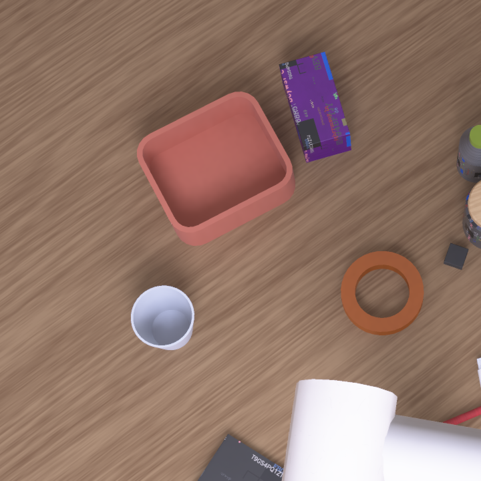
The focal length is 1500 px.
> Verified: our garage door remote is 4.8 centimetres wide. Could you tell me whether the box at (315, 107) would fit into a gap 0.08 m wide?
Yes
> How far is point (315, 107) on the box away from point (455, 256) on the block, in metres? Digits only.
0.29
